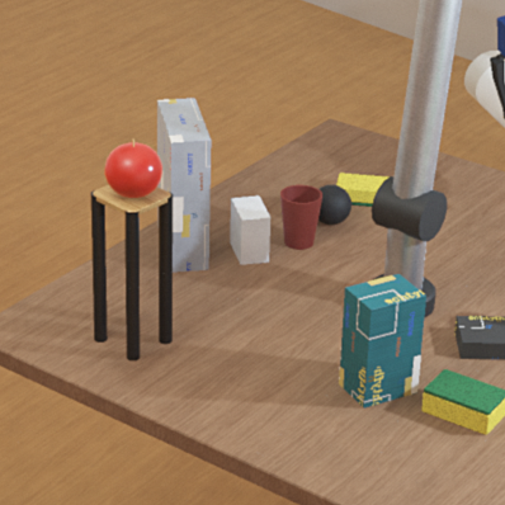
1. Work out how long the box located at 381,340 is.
Approximately 0.17 m
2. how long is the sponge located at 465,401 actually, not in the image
Approximately 0.11 m
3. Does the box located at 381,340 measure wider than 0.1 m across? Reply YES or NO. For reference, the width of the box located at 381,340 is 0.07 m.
NO
